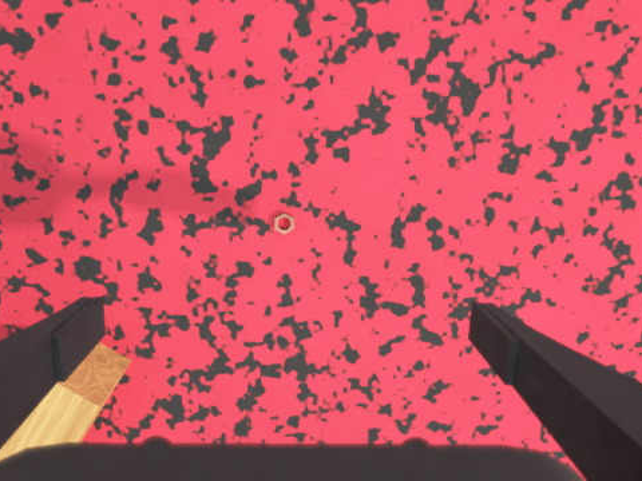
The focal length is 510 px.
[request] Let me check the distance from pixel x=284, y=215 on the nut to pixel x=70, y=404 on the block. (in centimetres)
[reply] 13.2 cm
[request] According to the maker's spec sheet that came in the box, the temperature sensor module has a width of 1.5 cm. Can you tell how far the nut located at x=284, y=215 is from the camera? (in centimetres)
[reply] 25.5 cm
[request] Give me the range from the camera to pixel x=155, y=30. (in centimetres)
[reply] 23.8 cm
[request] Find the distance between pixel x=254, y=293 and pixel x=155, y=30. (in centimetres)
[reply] 13.8 cm
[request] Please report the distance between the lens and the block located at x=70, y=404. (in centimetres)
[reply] 22.8 cm
